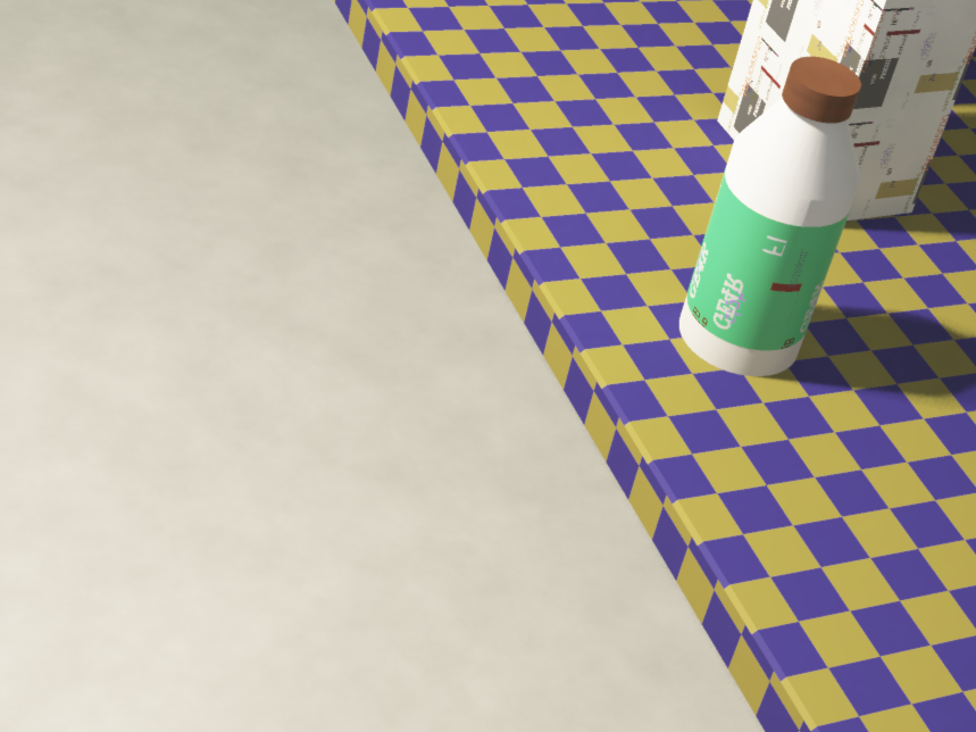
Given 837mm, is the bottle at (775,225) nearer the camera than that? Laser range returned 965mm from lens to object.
No
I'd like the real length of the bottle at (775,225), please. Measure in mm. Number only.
179
